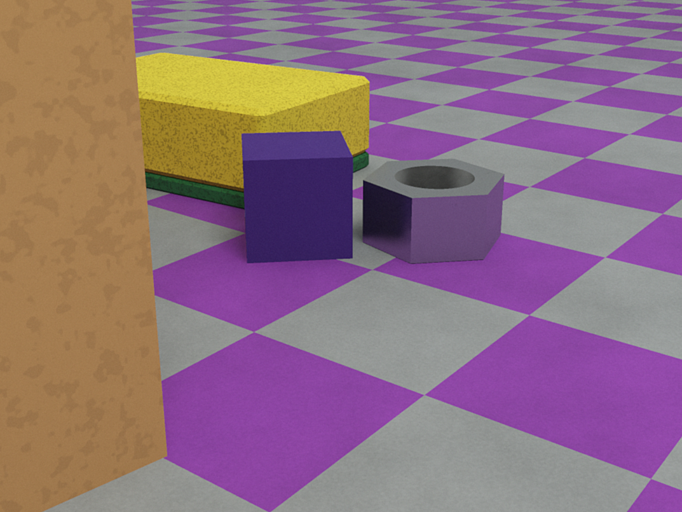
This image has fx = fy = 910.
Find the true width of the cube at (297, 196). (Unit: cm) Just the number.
3.1
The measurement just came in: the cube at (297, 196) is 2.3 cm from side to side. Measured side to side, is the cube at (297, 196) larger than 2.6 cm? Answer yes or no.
no
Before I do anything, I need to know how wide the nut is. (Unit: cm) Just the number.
3.2
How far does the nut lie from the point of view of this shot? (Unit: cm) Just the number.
19.4
